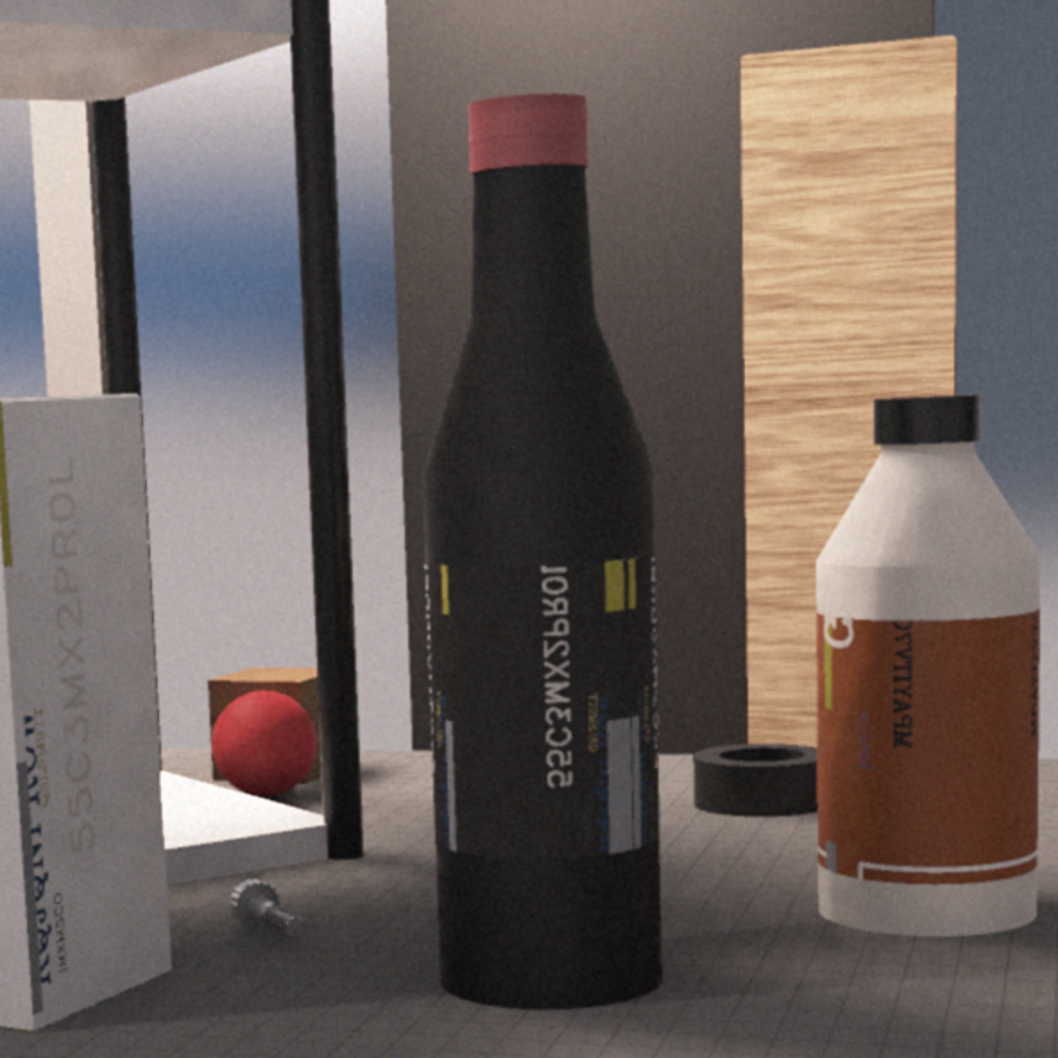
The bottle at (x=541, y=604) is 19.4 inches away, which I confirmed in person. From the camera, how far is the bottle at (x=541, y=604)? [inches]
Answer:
19.4
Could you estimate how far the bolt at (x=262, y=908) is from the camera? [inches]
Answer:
23.2
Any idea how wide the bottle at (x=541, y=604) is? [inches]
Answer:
2
